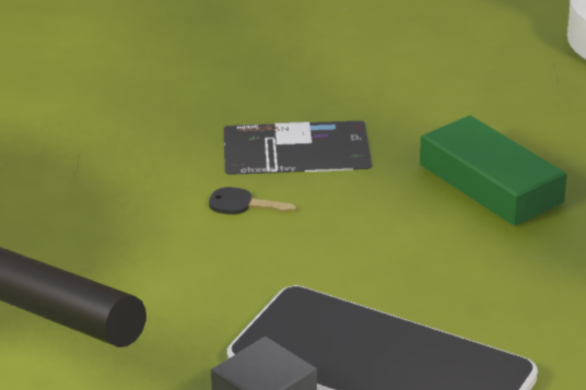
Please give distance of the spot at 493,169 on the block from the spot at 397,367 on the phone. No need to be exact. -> ~0.17 meters
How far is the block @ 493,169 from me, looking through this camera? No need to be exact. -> ~0.97 meters
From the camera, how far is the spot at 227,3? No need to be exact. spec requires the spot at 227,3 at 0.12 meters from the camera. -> ~1.19 meters
